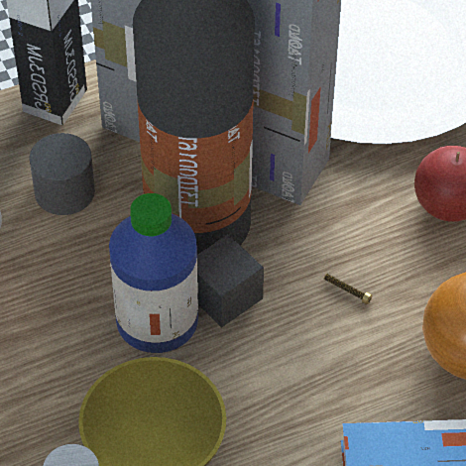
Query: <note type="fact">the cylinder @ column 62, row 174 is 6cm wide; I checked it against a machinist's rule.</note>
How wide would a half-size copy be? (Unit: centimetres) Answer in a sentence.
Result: That comes to 3cm.
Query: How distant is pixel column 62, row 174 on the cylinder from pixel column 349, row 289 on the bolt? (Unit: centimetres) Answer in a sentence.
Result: I get 30cm.
